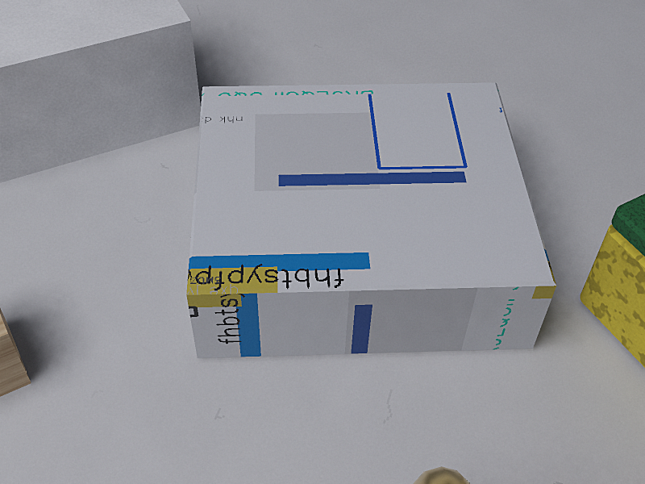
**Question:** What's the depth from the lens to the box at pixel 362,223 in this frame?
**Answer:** around 0.214 m

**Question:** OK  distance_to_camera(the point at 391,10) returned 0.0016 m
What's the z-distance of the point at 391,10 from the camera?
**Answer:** It looks closer to 0.33 m, so I'd double-check that 0.0016 m.

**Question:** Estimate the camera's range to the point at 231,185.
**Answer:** around 0.222 m

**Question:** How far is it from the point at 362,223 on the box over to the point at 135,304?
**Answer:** around 0.069 m

